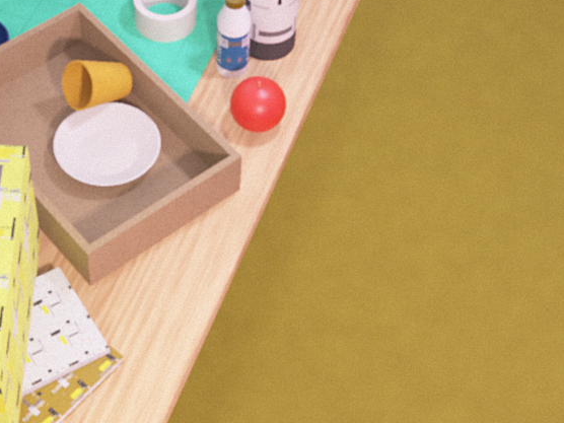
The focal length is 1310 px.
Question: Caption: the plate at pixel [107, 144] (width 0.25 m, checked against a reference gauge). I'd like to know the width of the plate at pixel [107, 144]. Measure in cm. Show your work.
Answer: Physical span = 25.0 cm (from the question)
There's nothing to calculate: the width is 25.0 cm.
